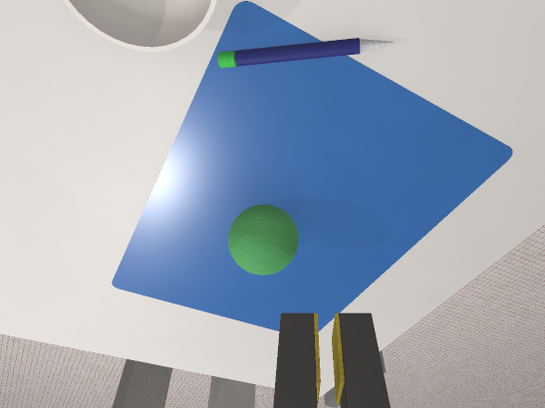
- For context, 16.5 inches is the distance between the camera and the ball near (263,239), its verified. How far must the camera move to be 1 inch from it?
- 15.5 inches
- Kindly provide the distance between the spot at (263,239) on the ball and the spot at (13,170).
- Roughly 10.7 inches
